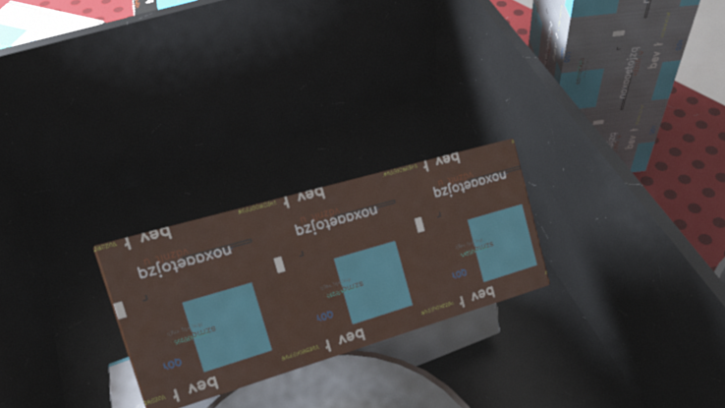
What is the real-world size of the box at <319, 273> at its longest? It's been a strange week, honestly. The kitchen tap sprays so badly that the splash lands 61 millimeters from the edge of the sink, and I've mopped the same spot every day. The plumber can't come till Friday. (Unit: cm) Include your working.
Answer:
Depth ≈ 26.9 cm
Endpoints: (120, 332), (529, 199)
Span in the image = √((529 − 120)² + (332 − 199)²) = 430 px
Focal length ≈ 710 px
True span = depth × span in the image / focal length = 26.9 × 430 / 710 = 16.3 cm
